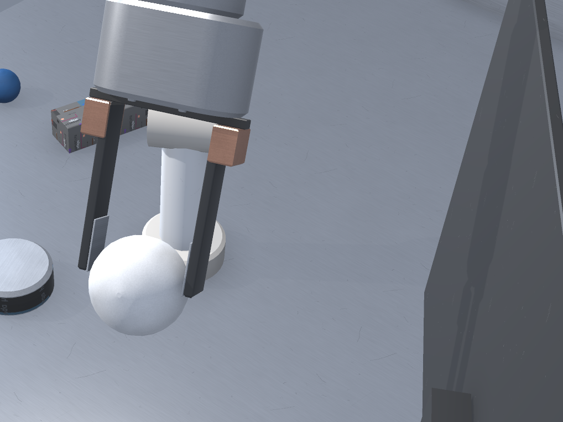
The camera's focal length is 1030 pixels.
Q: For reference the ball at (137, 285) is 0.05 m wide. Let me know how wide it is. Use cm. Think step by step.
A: True span = 5.0 cm (from the question)
Answer: 5.0 cm
